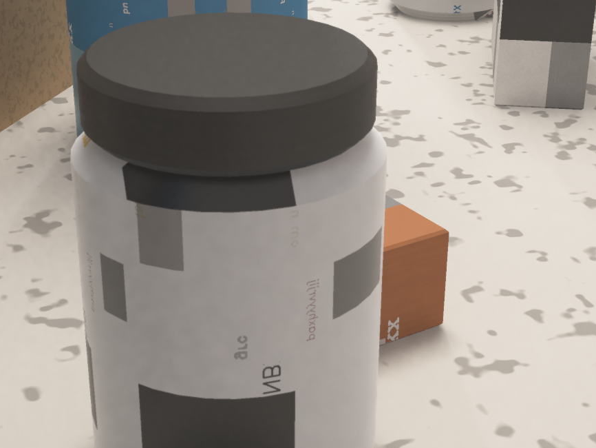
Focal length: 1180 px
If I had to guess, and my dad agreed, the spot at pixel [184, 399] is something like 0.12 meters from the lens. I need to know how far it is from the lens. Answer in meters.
roughly 0.228 meters
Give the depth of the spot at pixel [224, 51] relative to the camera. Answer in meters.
roughly 0.23 meters
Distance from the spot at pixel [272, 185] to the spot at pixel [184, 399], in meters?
roughly 0.047 meters
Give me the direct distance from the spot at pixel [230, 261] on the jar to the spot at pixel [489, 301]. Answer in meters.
roughly 0.14 meters
